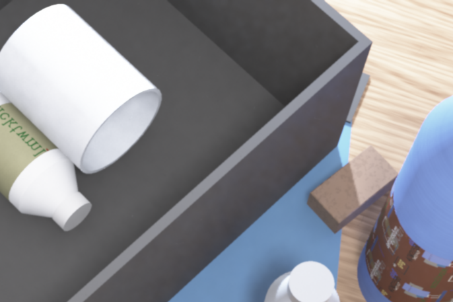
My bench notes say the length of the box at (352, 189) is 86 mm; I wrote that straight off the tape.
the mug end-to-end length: 159 mm.
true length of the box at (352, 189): 86 mm.
